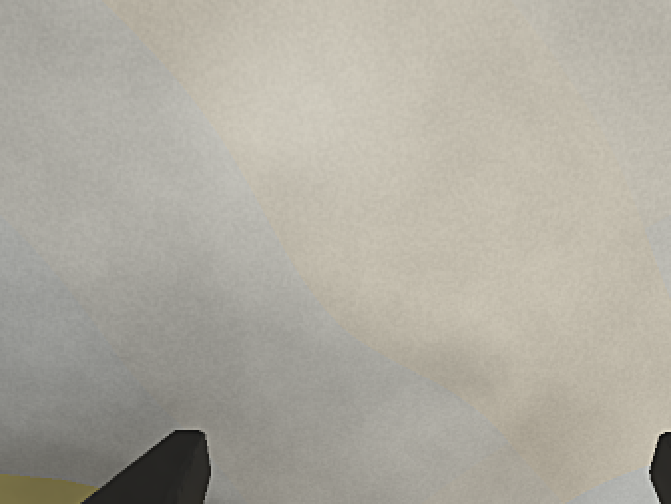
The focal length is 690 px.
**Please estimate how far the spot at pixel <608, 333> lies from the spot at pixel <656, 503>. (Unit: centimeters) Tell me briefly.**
Roughly 4.7 centimetres in a straight line.

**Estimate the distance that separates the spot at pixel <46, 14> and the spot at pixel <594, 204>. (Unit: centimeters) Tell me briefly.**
Straight line: 9.5 centimetres.

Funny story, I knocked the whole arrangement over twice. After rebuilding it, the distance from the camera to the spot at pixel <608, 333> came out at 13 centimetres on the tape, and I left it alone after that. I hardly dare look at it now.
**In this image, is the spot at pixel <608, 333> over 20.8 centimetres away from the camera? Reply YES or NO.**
NO

